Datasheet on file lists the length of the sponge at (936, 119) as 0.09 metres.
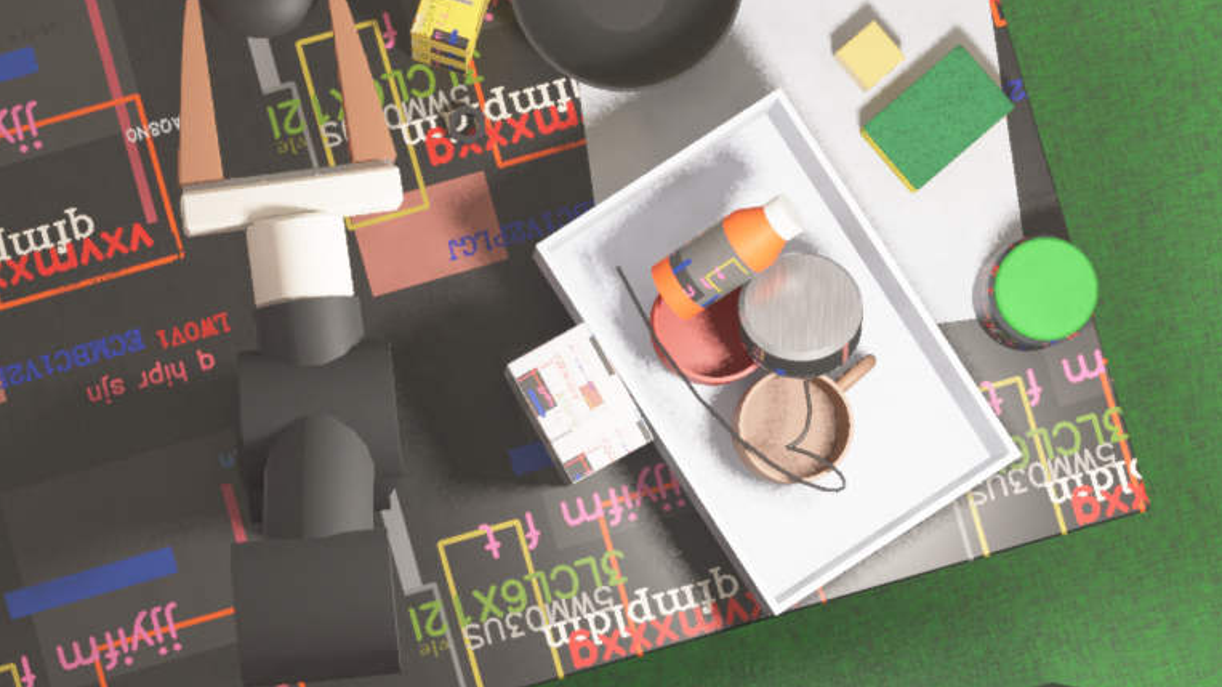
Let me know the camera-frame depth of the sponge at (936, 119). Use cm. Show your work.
Actual size ≈ 9.0 cm (as stated)
Edges: (886, 162), (987, 75)
Size in pixels = √((987 − 886)² + (162 − 75)²) = 133 px
Focal length ≈ 4460 px
Depth = focal length × actual size / size in pixels = 4460 × 9.0 / 133 = 301.8 cm
